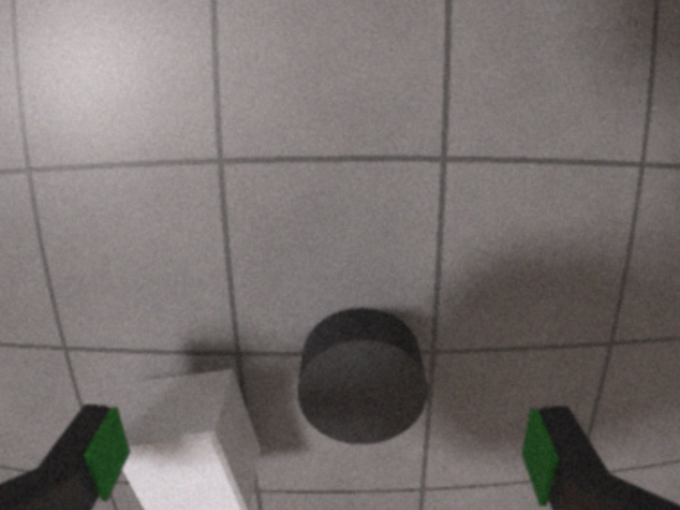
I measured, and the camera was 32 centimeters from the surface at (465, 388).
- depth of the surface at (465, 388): 32 centimeters
